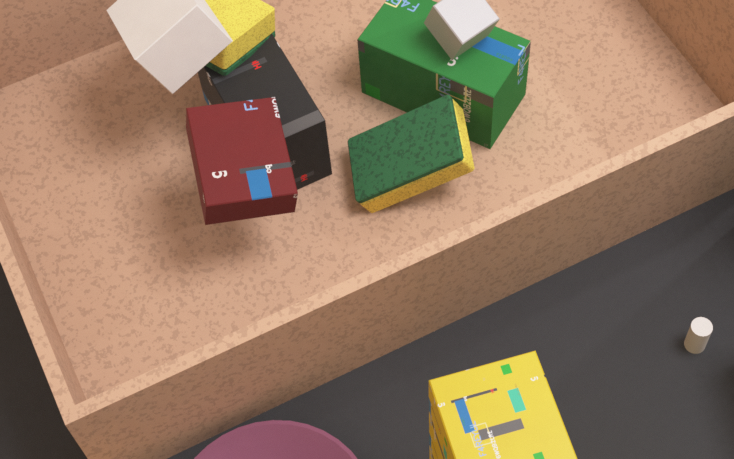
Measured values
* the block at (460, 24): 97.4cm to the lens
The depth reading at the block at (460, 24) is 97.4cm.
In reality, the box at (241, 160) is 7.1cm wide.
